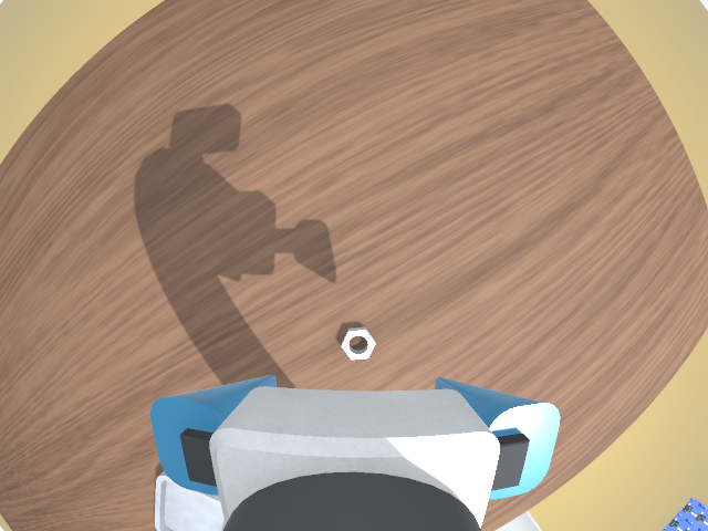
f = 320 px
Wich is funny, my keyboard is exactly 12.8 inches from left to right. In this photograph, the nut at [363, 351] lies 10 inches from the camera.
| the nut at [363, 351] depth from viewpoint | 10 inches |
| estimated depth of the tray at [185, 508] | 10.1 inches |
